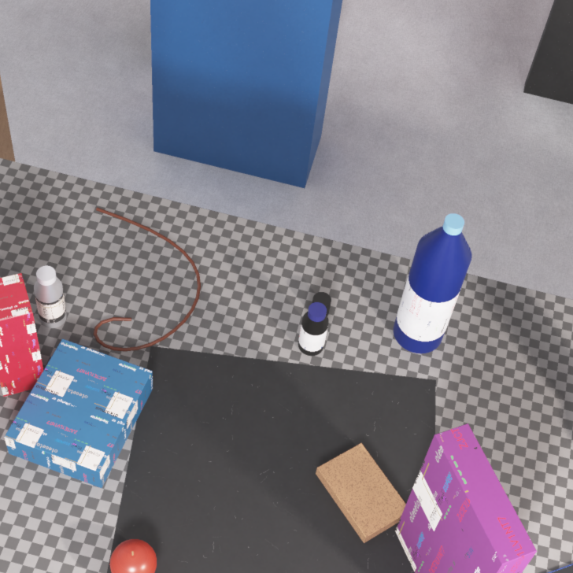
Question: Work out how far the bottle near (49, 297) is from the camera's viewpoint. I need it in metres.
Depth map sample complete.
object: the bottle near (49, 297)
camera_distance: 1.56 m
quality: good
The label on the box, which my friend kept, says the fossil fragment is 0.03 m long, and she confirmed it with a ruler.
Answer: 1.56 m.

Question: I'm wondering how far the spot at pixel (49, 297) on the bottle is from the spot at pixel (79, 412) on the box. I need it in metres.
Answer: 0.18 m.

